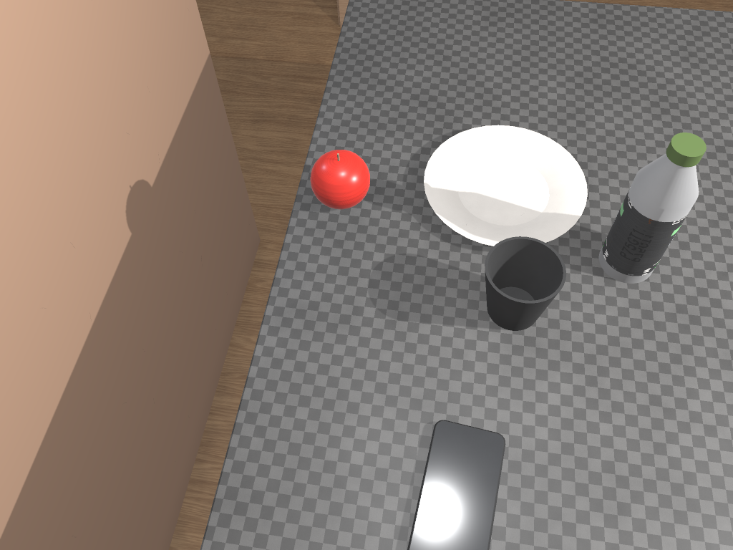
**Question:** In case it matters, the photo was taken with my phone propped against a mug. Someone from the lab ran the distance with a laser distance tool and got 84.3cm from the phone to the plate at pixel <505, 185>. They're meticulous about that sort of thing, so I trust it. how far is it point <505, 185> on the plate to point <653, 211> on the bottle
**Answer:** I get 22cm.

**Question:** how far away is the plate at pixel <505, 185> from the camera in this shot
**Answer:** 84.3cm.

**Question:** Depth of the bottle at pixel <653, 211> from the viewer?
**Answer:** 65.9cm.

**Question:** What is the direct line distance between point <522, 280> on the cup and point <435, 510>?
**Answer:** 27.5cm

